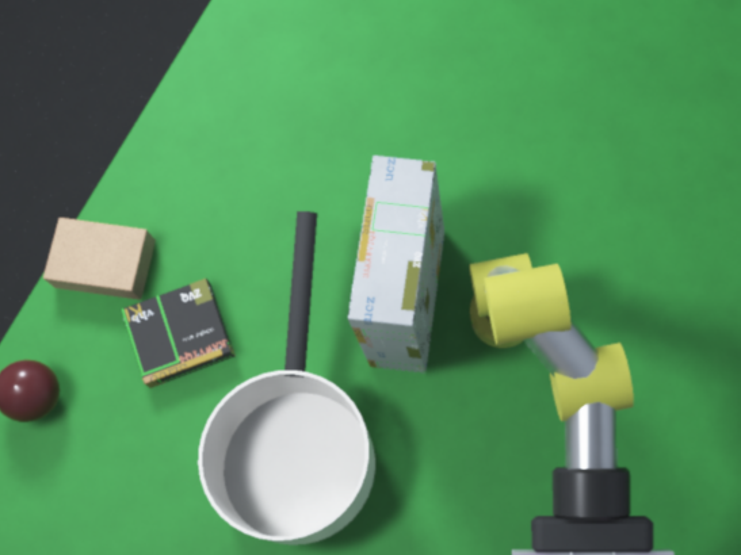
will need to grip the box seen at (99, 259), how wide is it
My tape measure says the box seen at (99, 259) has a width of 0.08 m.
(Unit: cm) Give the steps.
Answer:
Physical span = 8.0 cm (given)
So the width is 8.0 cm.
